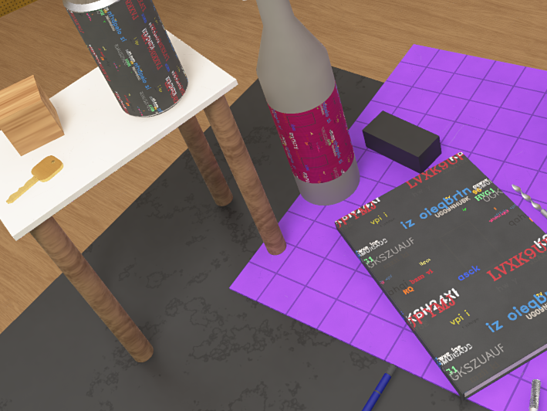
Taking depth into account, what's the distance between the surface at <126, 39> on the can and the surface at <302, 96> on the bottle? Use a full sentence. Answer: Measured in 3D, the distance from the surface at <126, 39> on the can to the surface at <302, 96> on the bottle is 8.2 inches.
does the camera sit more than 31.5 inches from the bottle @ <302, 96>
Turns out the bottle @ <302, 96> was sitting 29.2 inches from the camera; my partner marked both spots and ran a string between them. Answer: no
